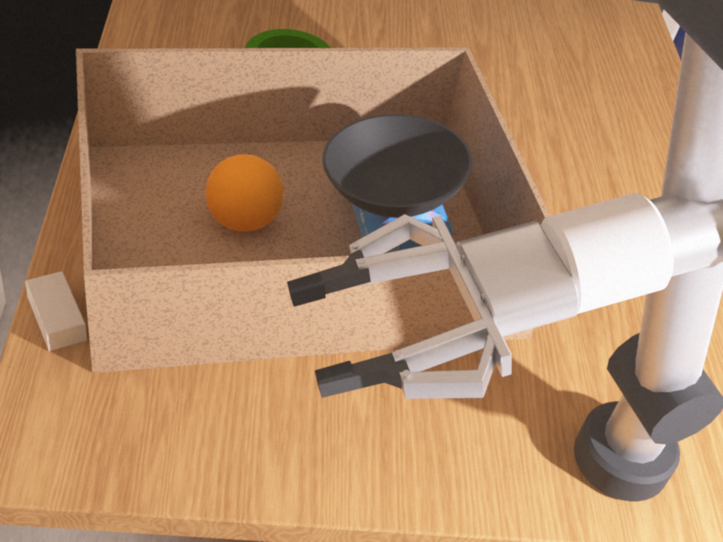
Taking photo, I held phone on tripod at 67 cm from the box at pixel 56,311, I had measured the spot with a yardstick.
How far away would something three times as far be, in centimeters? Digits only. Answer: 201
